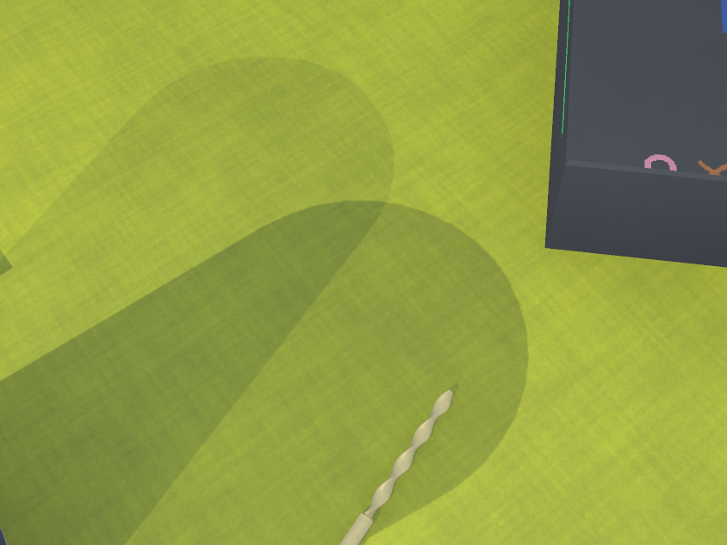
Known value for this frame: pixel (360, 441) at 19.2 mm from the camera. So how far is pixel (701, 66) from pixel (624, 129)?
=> Approximately 2.6 cm.
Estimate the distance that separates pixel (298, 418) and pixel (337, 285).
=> Roughly 3.4 cm in a straight line.
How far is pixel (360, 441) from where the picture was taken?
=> 19.2 mm can't be right. It looks like about 19.2 cm.
